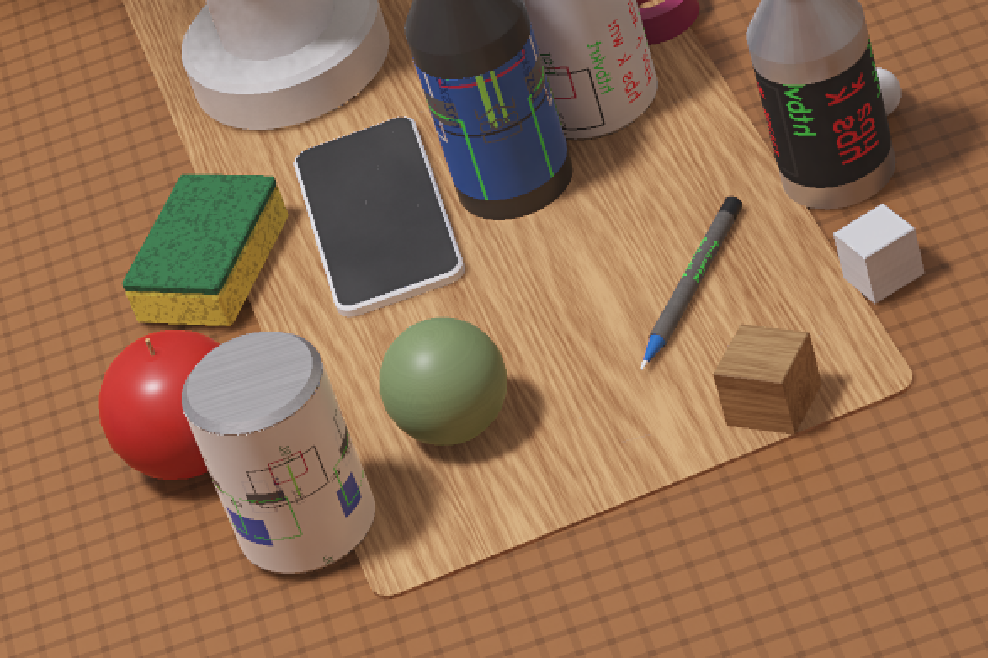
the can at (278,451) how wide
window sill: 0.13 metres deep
About 0.07 metres.
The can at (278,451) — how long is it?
About 0.13 metres.
